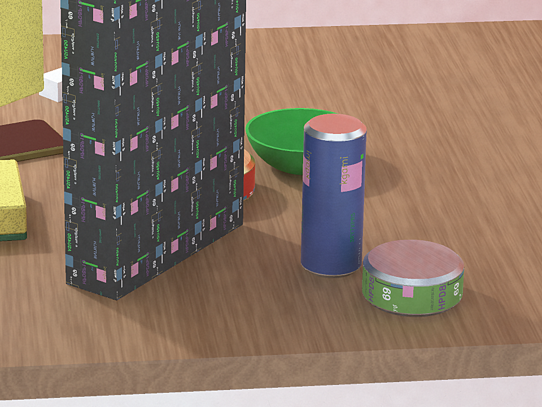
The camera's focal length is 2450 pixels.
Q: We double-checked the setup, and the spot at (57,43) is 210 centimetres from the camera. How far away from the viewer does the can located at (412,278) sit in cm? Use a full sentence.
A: The can located at (412,278) is at a depth of 163 centimetres.
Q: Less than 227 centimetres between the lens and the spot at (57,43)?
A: Yes
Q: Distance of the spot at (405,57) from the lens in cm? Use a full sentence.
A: The spot at (405,57) has a depth from the camera of 208 centimetres.
